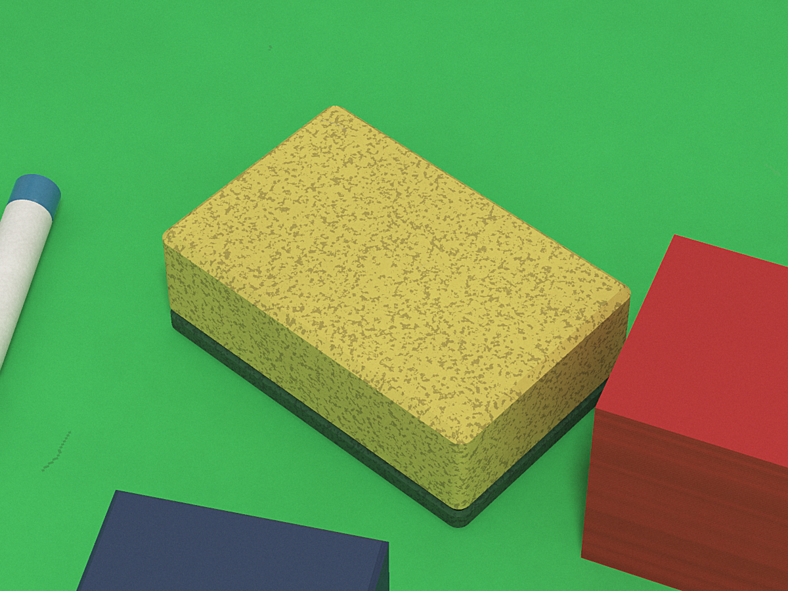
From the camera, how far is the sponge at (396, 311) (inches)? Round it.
Roughly 21 in.
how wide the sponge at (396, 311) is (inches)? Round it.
Probably around 3 in.
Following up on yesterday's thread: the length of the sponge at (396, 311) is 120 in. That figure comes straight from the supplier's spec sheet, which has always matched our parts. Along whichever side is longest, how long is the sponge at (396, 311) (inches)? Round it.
That 120 in doesn't fit this picture. I'd estimate 4 in.
